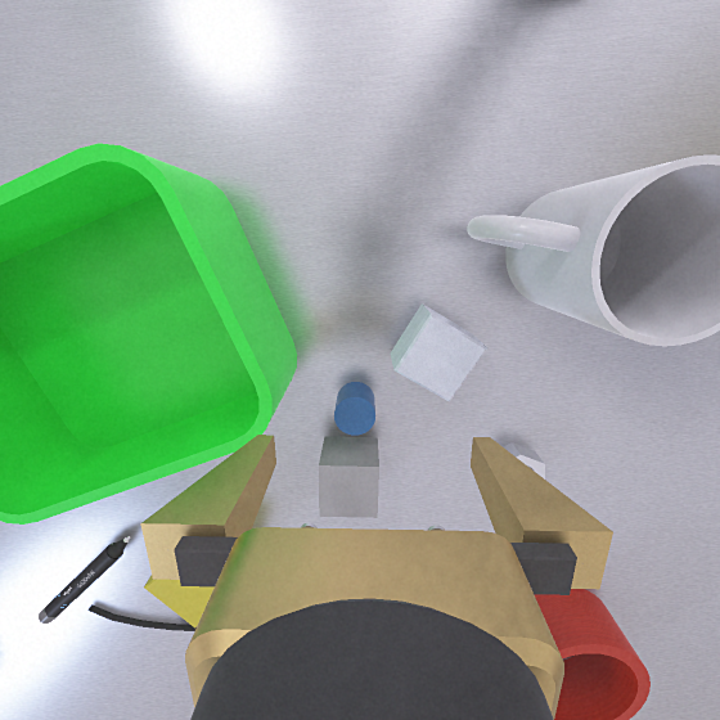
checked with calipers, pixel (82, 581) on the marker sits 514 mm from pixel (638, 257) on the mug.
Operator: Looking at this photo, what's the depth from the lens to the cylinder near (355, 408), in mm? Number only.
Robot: 283
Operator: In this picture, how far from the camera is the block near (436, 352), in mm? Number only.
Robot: 257
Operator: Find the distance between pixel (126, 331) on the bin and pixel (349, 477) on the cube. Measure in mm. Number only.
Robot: 200
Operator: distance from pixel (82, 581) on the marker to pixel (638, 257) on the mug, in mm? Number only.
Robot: 514
